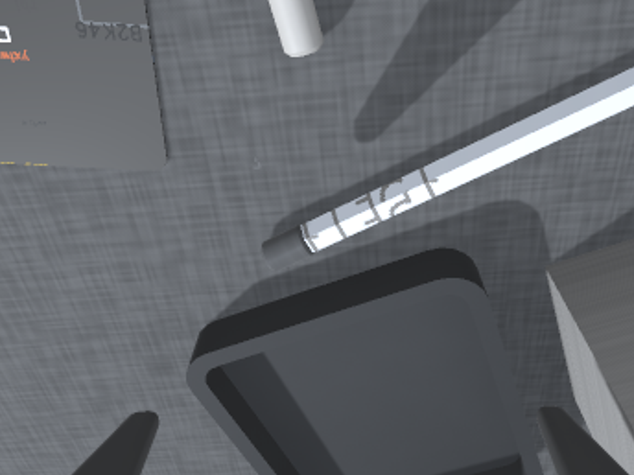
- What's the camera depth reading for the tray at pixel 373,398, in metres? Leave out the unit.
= 0.17
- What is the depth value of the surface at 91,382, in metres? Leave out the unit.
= 0.17
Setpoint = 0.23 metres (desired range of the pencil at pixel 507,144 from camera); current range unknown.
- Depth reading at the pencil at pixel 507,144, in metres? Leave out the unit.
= 0.12
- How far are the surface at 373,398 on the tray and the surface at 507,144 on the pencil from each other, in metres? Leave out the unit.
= 0.09
